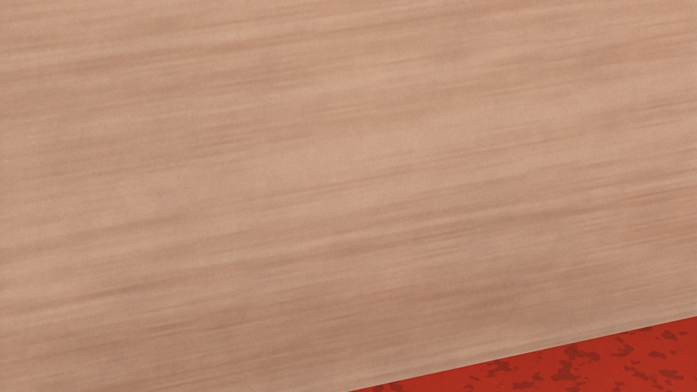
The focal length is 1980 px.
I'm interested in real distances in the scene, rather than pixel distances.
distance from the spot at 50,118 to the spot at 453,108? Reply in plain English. I get 12.4 cm.
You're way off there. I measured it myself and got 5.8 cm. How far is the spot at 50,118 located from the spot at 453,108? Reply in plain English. Straight line: 5.8 cm.
